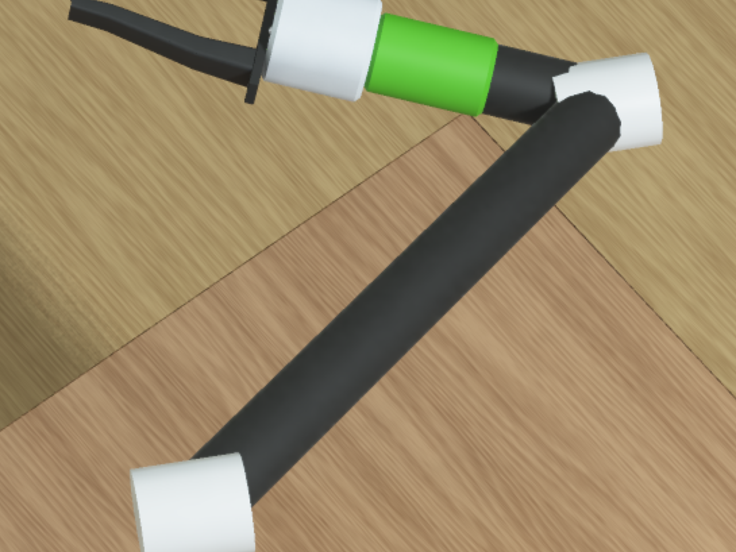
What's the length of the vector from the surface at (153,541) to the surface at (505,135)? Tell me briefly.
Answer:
5.4ft
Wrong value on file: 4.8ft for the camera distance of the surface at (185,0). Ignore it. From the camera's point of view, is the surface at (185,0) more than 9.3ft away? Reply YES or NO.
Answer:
YES
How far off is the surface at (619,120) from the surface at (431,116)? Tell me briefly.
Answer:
roughly 4.2ft
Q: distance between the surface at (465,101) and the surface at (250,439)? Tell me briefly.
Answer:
approx 1.3ft
